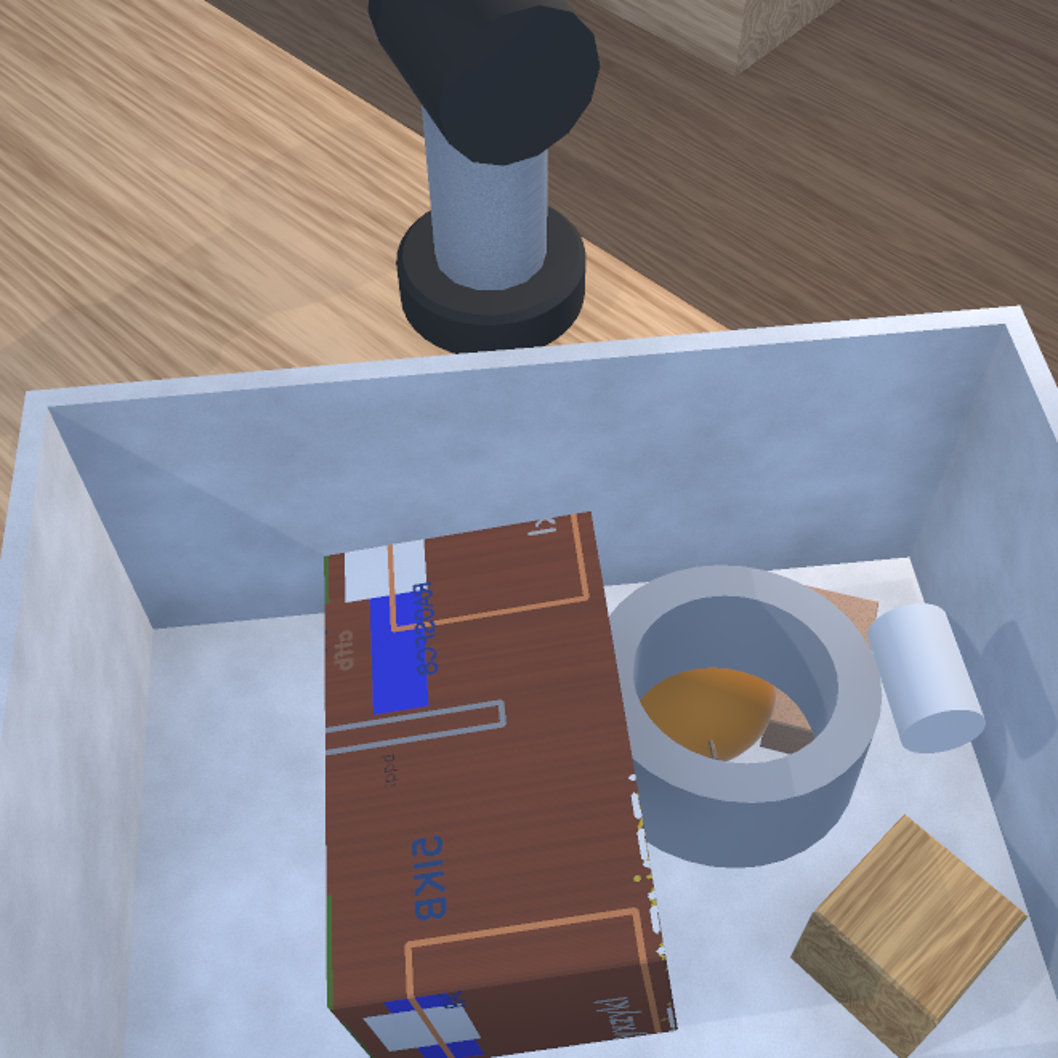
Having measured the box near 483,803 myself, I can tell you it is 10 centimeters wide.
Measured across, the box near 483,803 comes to 10 centimeters.
